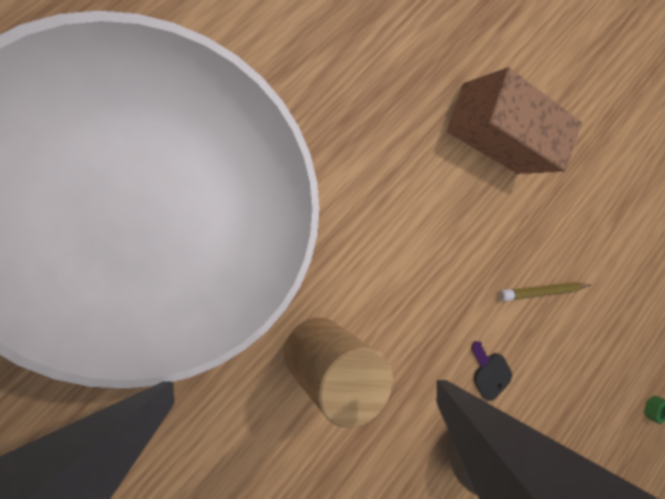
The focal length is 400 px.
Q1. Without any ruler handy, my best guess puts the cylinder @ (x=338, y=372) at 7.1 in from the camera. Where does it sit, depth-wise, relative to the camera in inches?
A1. Approx. 6.4 in.

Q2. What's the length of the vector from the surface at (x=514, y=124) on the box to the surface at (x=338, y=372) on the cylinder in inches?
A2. Approx. 5.9 in.

